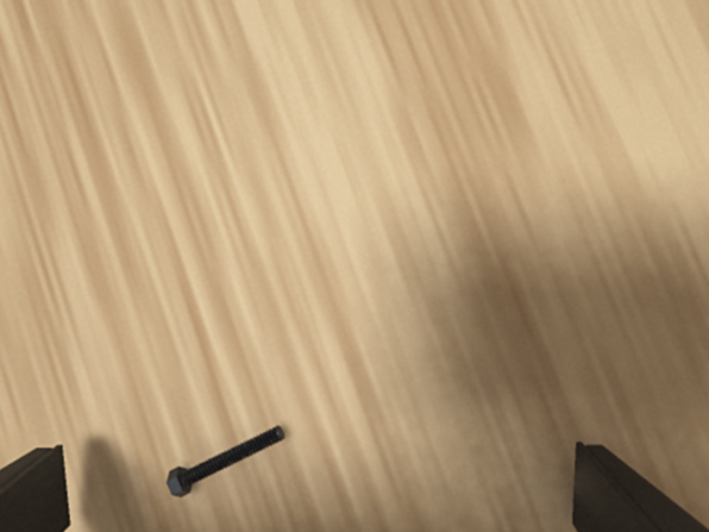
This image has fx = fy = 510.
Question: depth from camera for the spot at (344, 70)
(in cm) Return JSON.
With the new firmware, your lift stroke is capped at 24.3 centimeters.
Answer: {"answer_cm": 10}

